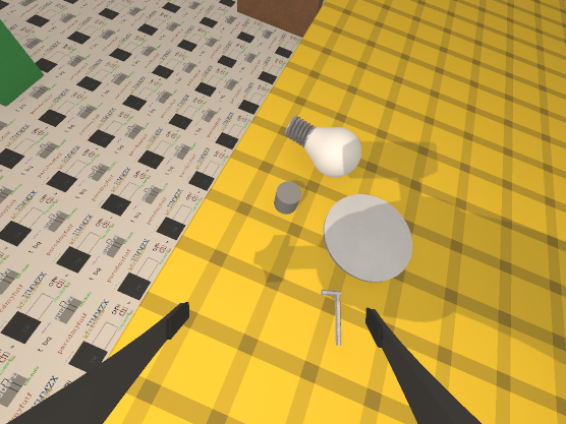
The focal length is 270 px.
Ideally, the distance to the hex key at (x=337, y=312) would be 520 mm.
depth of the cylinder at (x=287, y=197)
Around 255 mm
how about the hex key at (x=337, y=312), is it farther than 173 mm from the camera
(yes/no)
Yes
